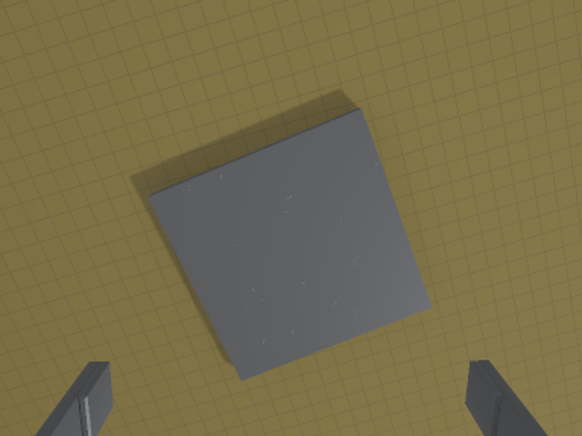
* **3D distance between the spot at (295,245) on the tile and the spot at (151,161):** 7.1 centimeters
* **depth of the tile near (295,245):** 22.9 centimeters
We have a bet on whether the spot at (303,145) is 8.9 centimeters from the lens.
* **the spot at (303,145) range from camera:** 21.9 centimeters
